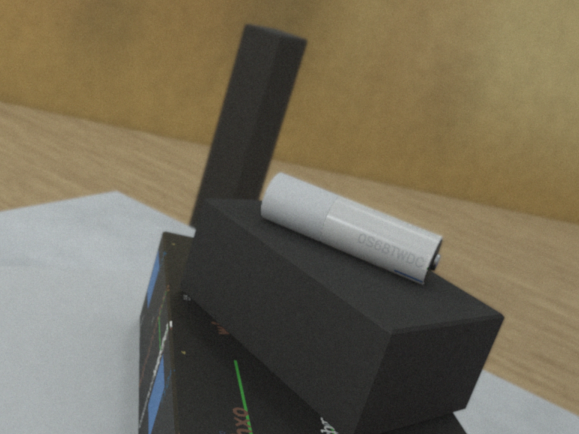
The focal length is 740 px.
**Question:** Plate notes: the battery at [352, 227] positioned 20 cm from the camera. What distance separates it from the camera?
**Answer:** 20 cm.

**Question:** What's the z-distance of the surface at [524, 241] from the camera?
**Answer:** The depth is 344.6 cm.

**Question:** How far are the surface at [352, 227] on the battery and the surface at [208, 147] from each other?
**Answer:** 314.5 cm

